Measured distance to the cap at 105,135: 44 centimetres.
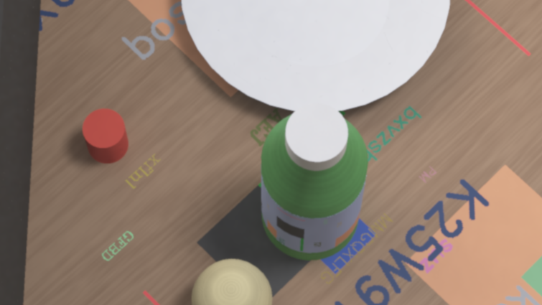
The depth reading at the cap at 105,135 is 44 centimetres.
